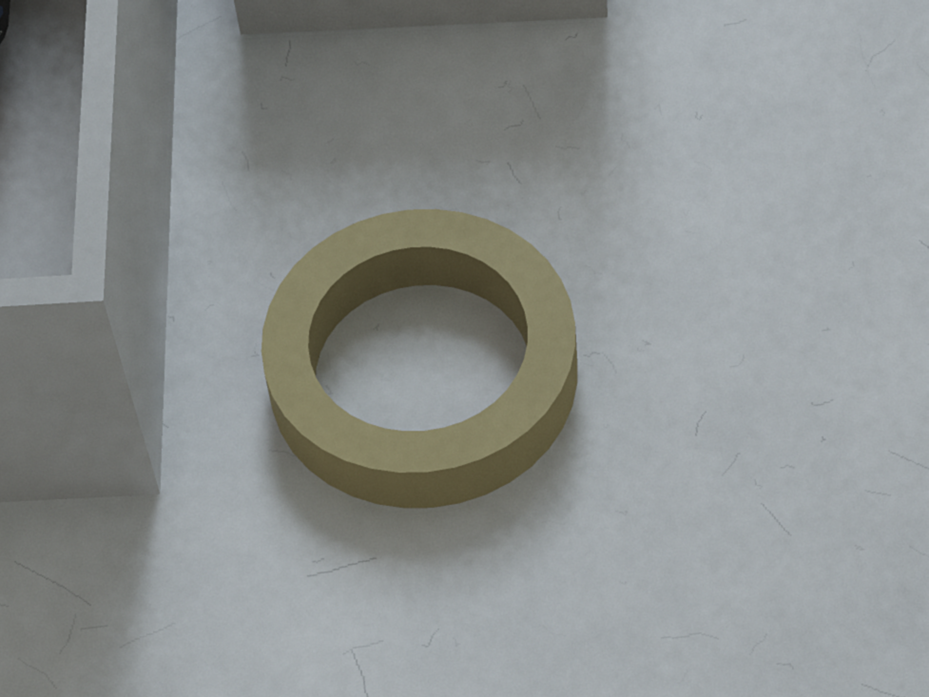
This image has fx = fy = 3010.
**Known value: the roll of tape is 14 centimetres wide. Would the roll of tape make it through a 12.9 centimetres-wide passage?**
No

